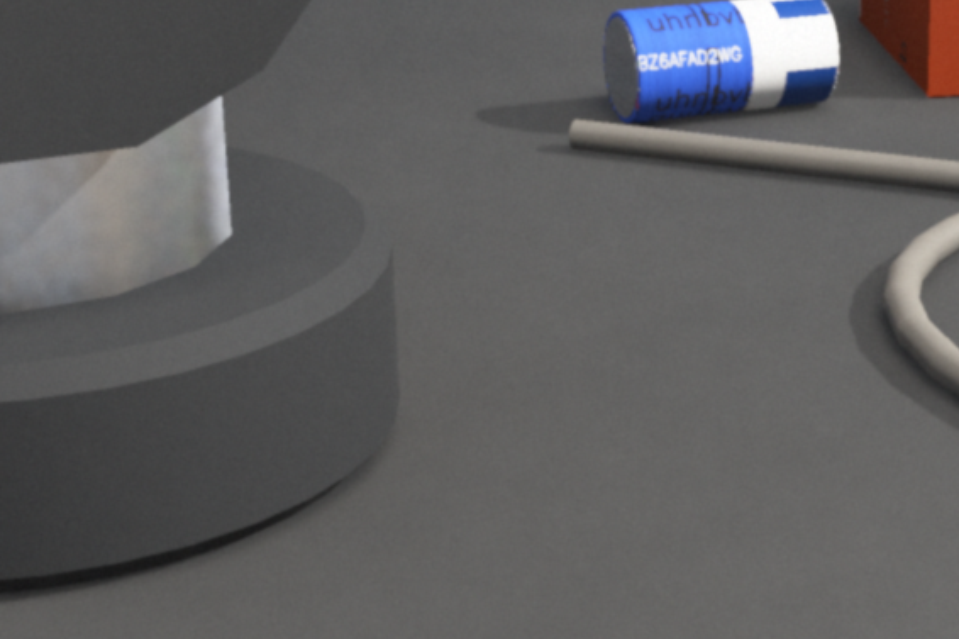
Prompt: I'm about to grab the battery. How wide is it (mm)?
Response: 25 mm.

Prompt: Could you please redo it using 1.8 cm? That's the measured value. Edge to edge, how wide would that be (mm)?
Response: 18 mm.

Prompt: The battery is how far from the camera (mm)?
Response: 425 mm.

